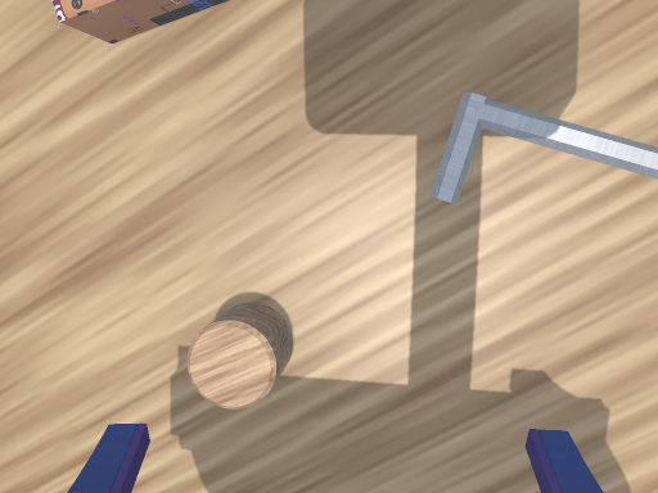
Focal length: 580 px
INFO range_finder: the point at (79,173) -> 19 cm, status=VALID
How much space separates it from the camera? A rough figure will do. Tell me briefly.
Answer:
I'll go with the given 19 cm.
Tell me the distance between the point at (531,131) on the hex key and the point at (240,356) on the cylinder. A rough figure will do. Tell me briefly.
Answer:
It comes to 10 cm.
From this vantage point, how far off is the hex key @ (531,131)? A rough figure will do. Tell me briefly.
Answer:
That's 16 cm.
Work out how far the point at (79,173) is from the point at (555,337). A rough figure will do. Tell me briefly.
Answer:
Straight line: 16 cm.
